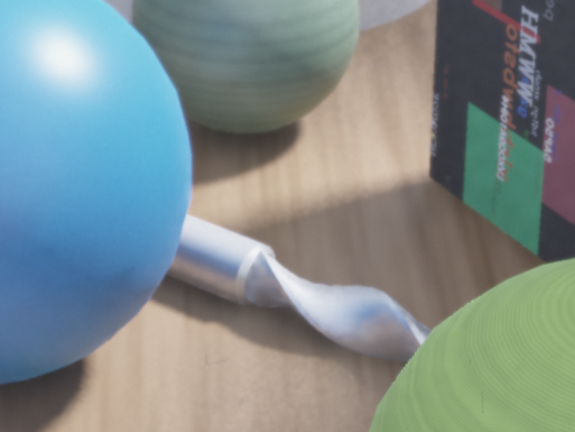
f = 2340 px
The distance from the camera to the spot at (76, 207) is 34.4cm.
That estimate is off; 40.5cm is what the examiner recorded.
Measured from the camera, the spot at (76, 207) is 40.5cm away.
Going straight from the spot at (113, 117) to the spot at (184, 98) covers 11.3cm.
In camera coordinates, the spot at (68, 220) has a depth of 40.5cm.
